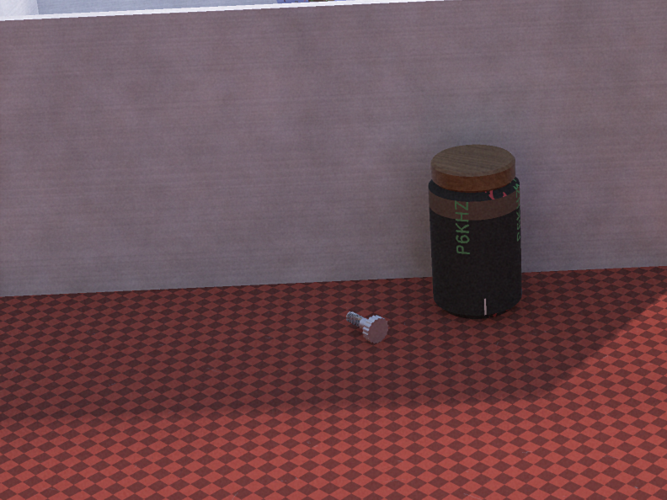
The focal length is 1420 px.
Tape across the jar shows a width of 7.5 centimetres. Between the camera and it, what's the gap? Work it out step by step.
Actual size = 7.5 cm (your figure)
Endpoints: (431, 233), (520, 229)
Size in pixels = sqrt((520 - 431)^2 + (233 - 229)^2) = 89 px
Distance from the camera = focal length * actual size / size in pixels = 1420 * 7.5 / 89 = 119.7 cm
